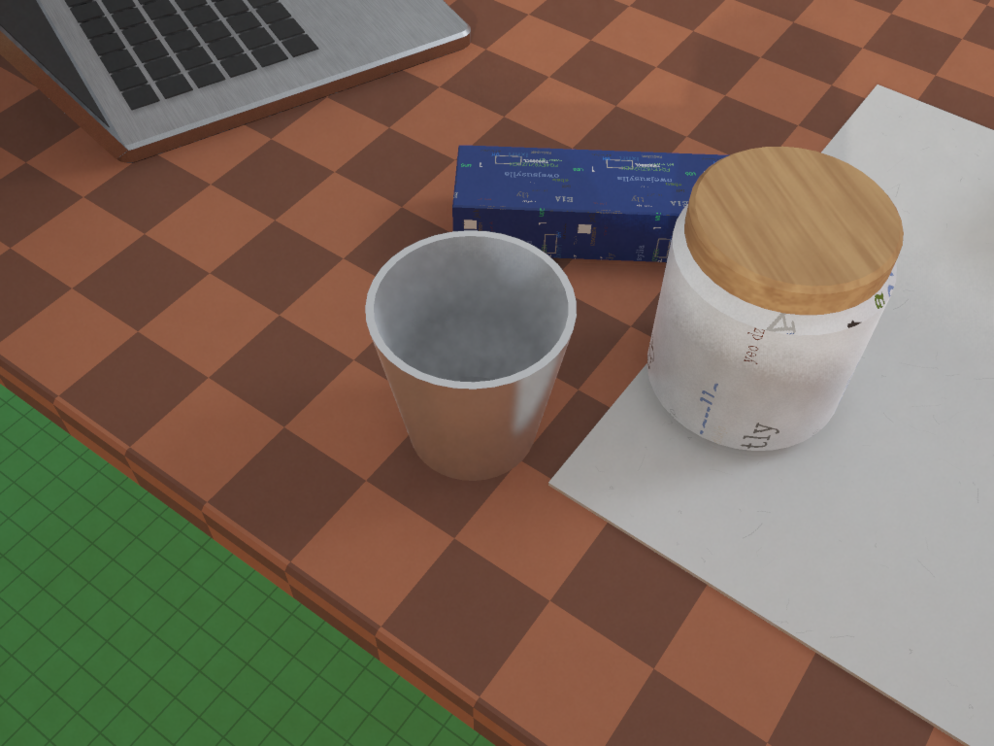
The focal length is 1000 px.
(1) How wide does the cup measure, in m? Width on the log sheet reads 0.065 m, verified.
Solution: 0.065 m.
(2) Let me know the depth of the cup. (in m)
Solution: Roughly 0.378 m.
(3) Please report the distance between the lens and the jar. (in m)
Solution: Roughly 0.309 m.
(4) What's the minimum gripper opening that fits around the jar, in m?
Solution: Roughly 0.072 m.
